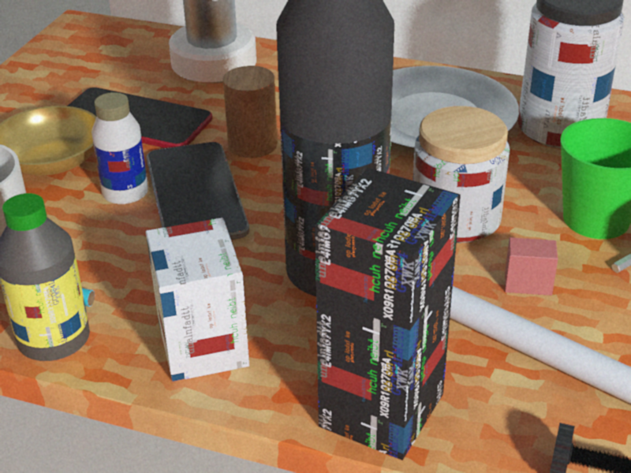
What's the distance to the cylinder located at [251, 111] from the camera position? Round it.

Approximately 1.01 m.

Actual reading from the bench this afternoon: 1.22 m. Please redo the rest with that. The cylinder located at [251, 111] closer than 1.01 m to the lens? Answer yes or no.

No.

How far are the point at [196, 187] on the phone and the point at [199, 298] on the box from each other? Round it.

Approximately 0.31 m.

